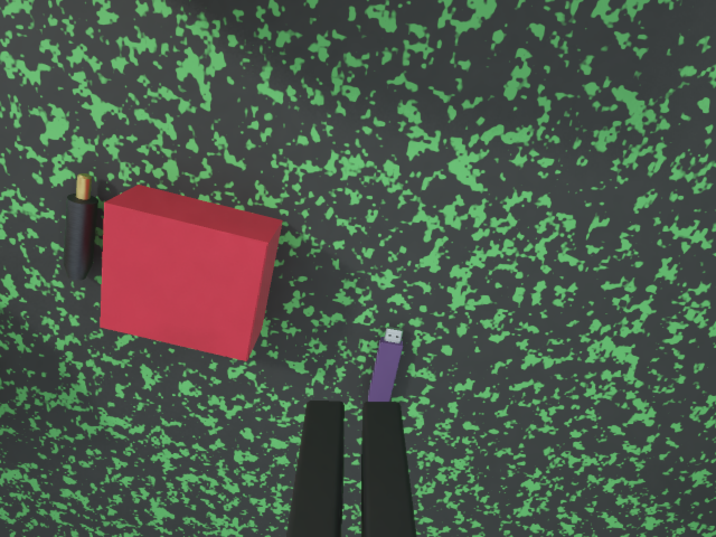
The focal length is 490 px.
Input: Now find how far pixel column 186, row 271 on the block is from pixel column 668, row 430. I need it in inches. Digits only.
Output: 9.8
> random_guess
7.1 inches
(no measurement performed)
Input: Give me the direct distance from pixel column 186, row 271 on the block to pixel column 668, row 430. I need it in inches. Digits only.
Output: 9.8
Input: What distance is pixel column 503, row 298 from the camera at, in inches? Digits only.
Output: 9
